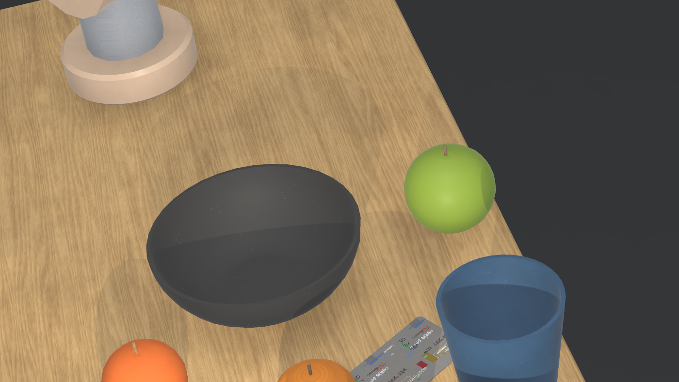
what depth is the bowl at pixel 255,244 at 1.37 metres
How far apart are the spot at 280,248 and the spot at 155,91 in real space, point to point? 0.27 metres
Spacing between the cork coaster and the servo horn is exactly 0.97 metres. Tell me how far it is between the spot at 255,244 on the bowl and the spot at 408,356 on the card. 0.19 metres
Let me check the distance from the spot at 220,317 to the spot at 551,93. 1.82 metres
